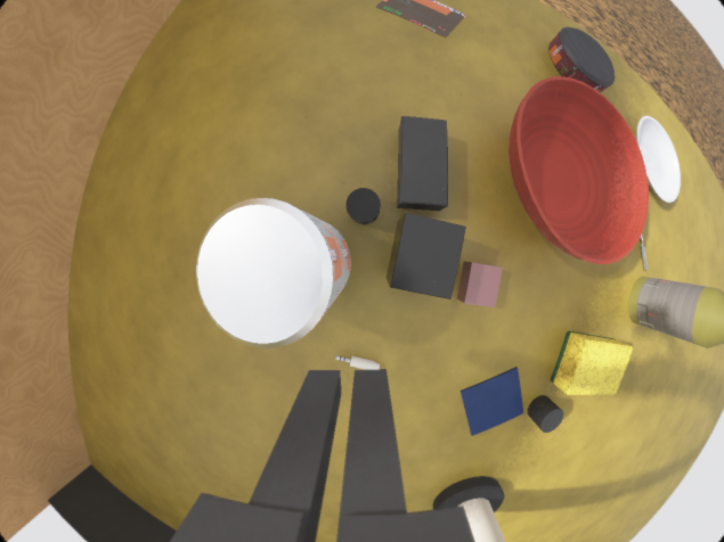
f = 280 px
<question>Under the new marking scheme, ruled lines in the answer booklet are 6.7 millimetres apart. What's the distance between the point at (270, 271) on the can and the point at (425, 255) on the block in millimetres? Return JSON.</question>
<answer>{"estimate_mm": 96}</answer>
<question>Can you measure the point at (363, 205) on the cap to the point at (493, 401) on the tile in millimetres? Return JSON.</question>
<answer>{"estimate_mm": 222}</answer>
